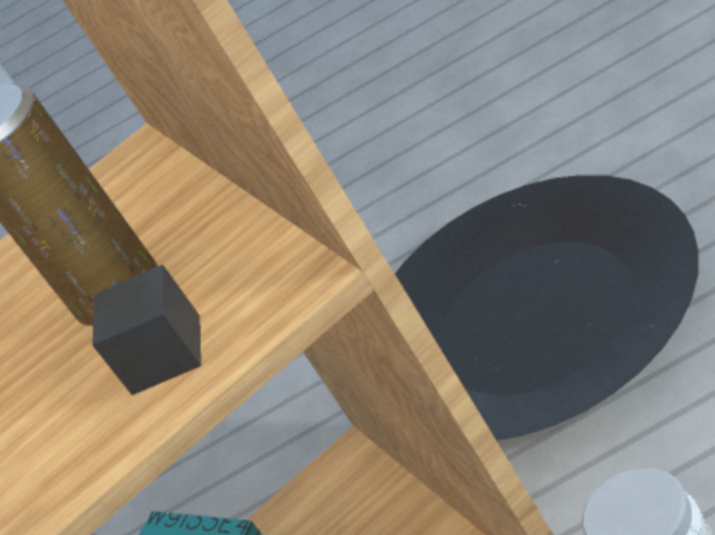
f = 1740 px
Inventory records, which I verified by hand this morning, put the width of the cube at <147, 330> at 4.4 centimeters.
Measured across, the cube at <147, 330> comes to 4.4 centimeters.
